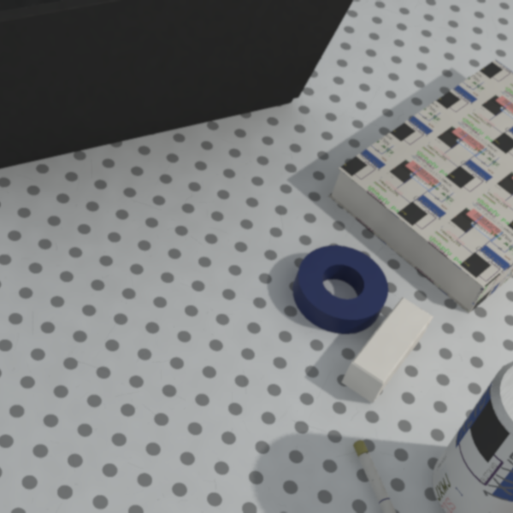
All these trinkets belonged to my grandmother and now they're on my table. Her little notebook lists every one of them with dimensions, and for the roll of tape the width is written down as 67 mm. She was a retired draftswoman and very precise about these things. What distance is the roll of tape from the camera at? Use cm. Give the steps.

Real size ≈ 6.7 cm (from the question)
Edge pixels: (297, 272), (382, 306)
Size in pixels = √((382 − 297)² + (306 − 272)²) = 92 px
Focal length ≈ 1170 px
Depth = focal length × real size / size in pixels = 1170 × 6.7 / 92 = 85.2 cm
